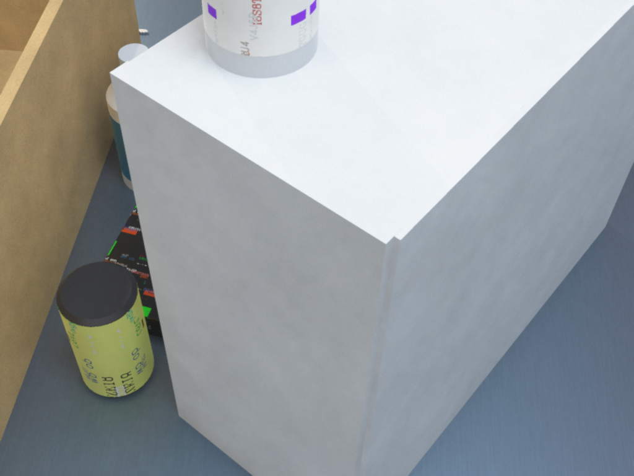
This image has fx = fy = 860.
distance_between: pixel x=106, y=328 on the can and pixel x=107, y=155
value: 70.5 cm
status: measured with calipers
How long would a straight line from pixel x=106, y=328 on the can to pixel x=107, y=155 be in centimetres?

70.5

